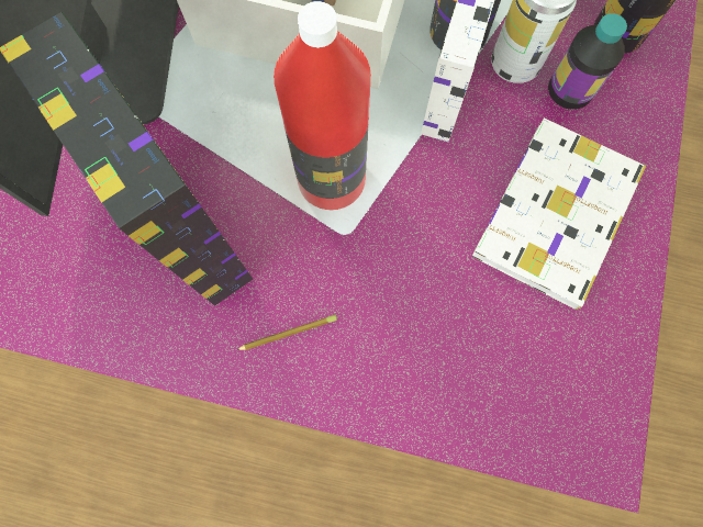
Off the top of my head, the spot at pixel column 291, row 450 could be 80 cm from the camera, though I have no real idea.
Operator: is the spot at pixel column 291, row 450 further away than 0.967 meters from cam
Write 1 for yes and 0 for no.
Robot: 1
